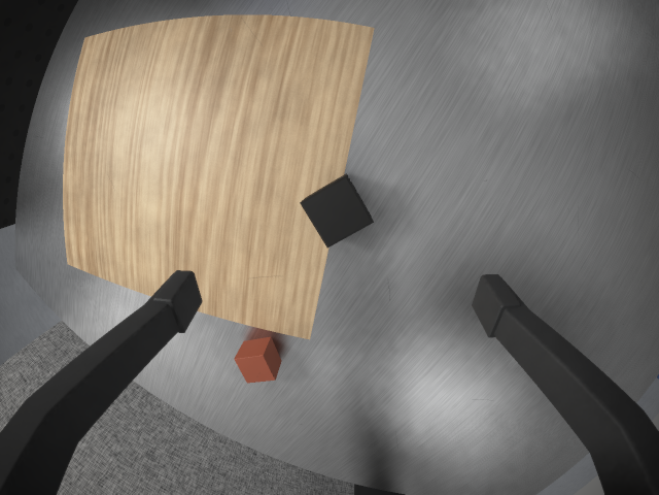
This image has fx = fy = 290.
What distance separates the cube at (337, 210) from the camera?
It's 17.1 cm away.
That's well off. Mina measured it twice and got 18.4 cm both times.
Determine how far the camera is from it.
18.4 cm from the camera.
